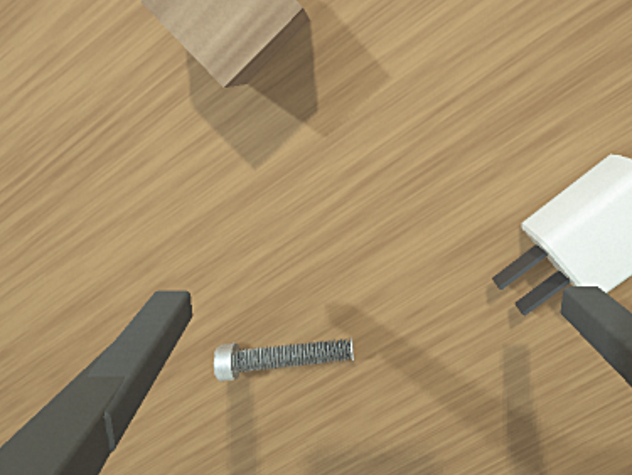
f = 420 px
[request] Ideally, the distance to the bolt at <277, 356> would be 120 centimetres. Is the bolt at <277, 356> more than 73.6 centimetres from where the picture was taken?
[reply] no
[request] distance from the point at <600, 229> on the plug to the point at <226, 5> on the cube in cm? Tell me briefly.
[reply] approx 12.2 centimetres
